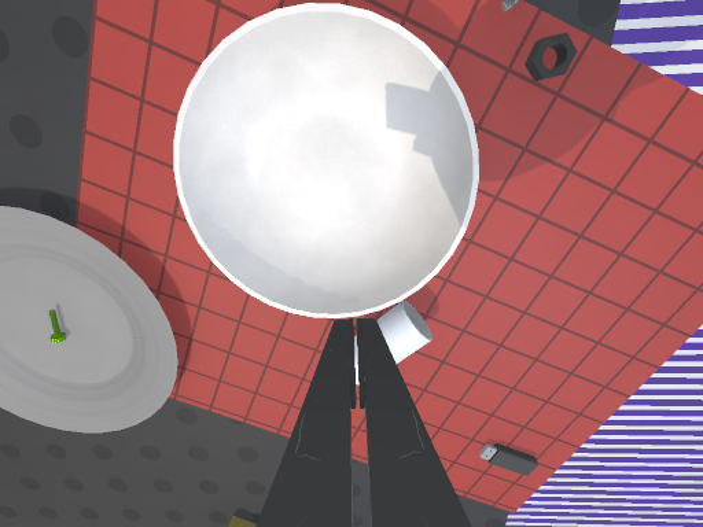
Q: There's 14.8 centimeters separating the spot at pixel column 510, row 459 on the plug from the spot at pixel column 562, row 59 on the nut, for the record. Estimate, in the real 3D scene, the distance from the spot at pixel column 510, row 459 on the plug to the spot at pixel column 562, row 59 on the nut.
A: 14.8 centimeters
